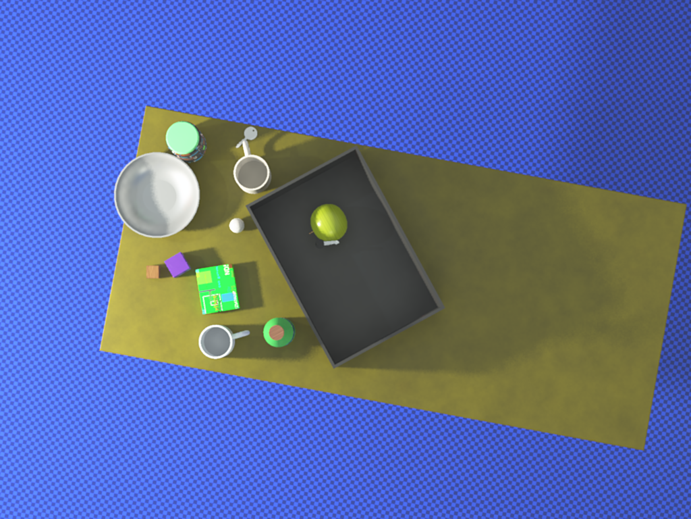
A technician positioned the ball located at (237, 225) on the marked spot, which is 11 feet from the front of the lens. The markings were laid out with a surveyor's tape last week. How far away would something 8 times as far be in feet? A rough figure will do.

88 feet.

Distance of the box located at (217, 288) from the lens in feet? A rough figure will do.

Around 11 feet.

